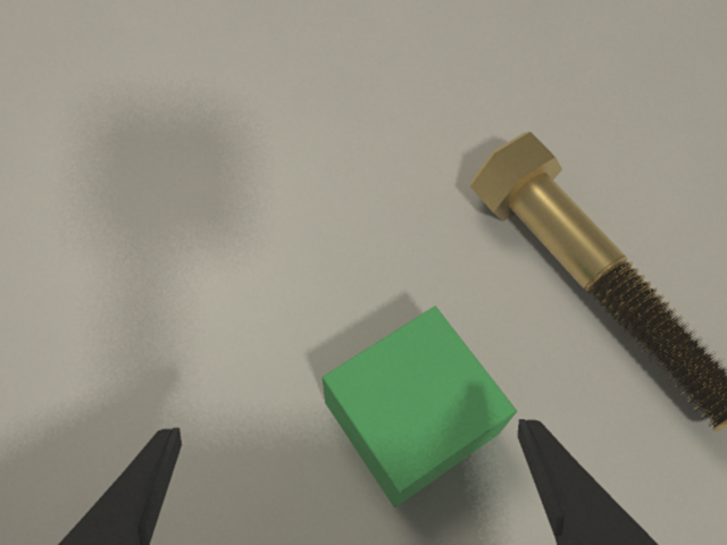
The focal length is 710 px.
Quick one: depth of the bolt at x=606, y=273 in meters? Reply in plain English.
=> The bolt at x=606, y=273 sits 0.207 m from the camera.
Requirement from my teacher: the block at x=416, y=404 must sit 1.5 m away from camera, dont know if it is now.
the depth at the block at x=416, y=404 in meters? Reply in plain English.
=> Measured from the camera, the block at x=416, y=404 is 0.181 m away.
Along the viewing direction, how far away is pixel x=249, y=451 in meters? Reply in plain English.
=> Pixel x=249, y=451 is at a depth of 0.2 m.
